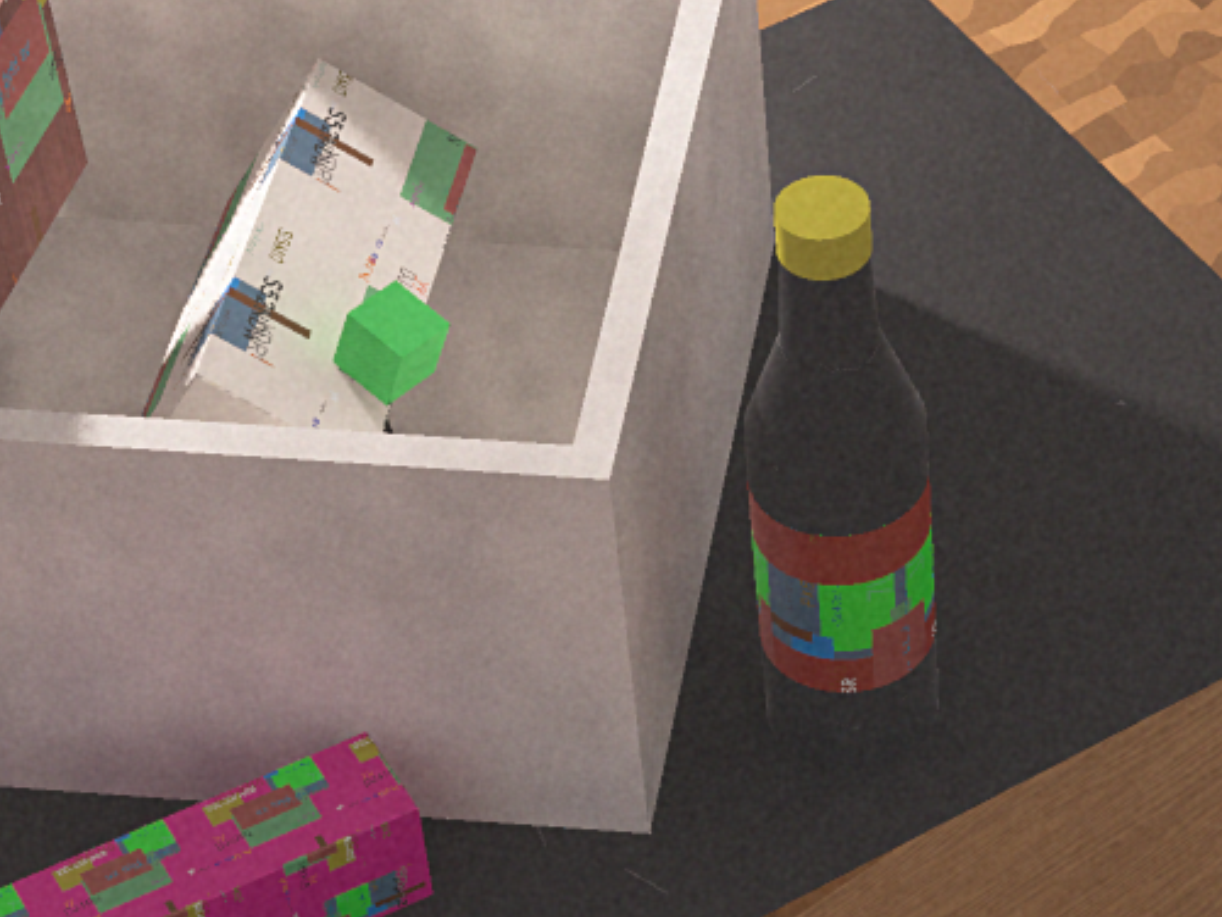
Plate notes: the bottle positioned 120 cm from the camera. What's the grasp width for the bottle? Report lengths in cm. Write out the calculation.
Depth ≈ 120.0 cm, as given
Opposite edges: (747, 479), (927, 467)
Size in pixels = √((927 − 747)² + (479 − 467)²) = 180 px
Focal length ≈ 4680 px
True size = depth × size in pixels / focal length = 120.0 × 180 / 4680 = 4.6 cm
